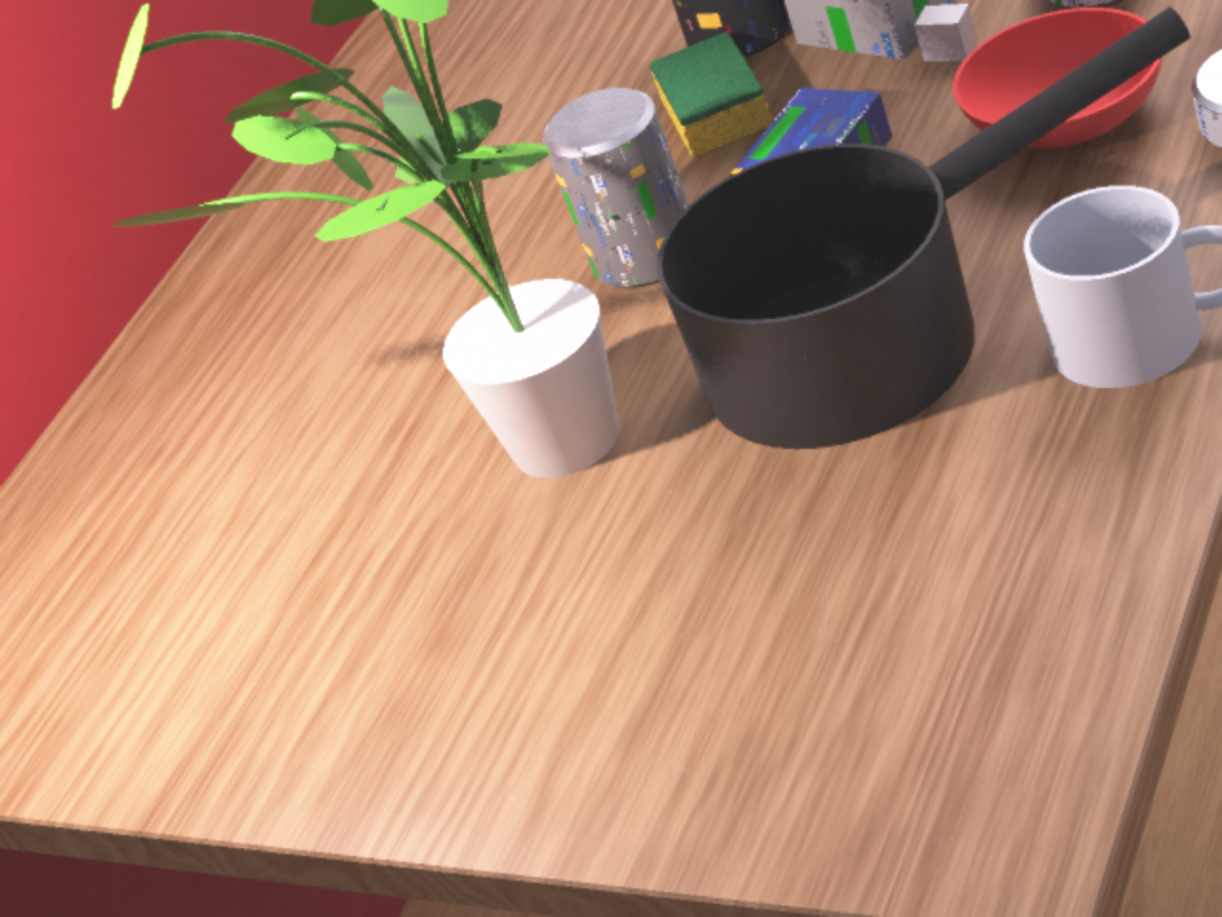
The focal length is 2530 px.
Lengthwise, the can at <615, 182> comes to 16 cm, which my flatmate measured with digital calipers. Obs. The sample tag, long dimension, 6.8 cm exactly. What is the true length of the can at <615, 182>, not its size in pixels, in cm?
16
